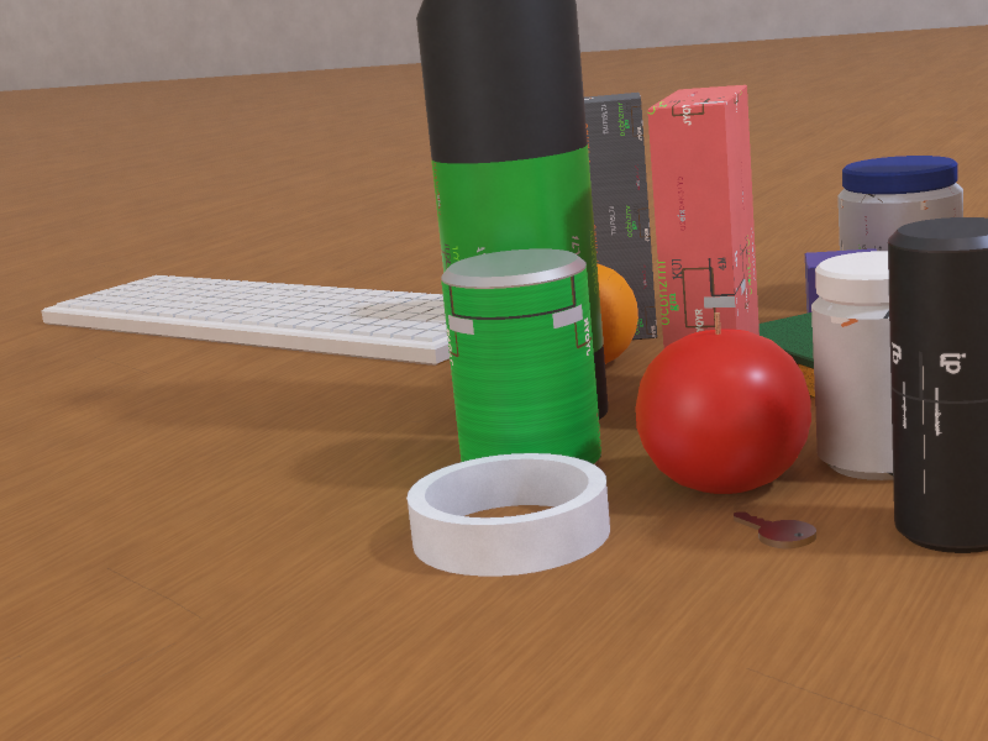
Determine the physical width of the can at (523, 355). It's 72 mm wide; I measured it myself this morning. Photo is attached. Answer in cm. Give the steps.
Physical span = 7.2 cm (given)
Answer: 7.2 cm
